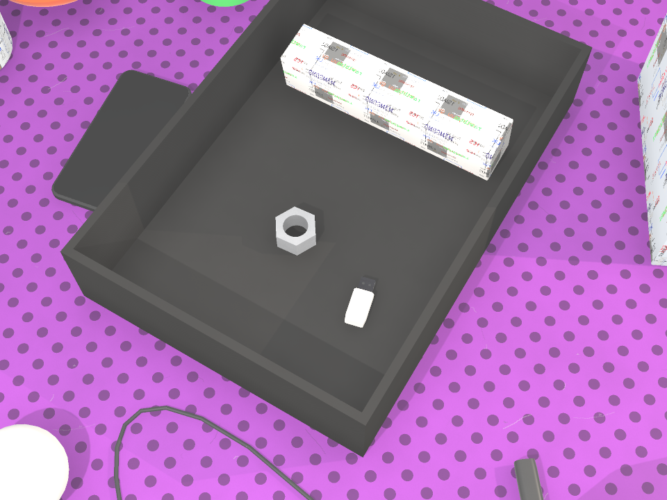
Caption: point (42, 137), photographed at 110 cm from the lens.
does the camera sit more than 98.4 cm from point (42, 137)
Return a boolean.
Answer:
true
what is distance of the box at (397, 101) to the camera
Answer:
around 104.5 cm
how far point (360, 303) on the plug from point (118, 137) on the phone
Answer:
around 34.8 cm
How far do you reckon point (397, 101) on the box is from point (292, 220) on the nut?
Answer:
around 17.6 cm
